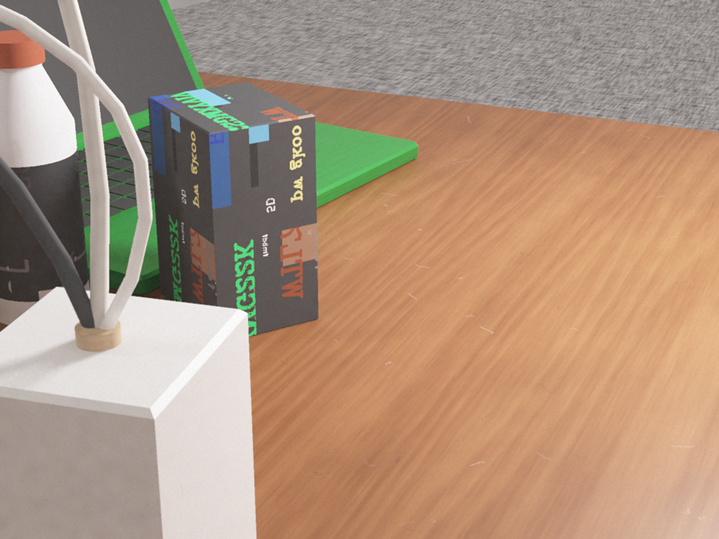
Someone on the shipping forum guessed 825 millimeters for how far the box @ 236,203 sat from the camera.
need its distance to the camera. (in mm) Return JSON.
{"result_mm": 671}
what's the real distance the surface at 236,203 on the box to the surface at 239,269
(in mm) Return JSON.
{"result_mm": 36}
